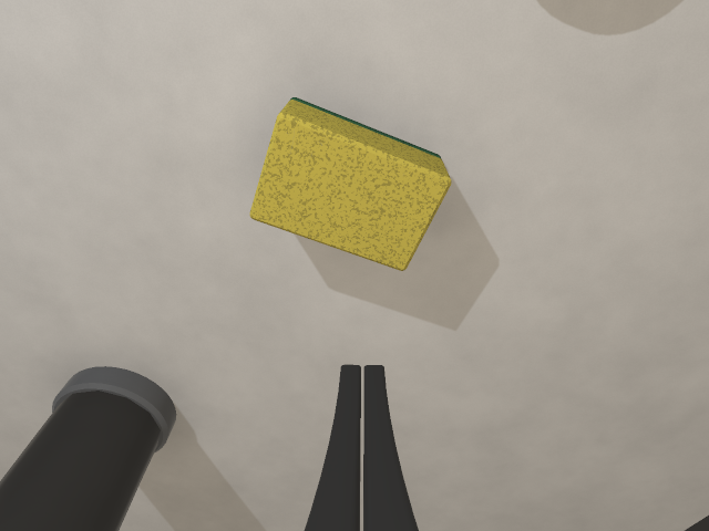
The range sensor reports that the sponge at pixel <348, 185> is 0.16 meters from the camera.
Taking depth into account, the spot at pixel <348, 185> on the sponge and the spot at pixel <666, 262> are 0.16 meters apart.
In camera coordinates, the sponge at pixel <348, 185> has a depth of 0.16 meters.
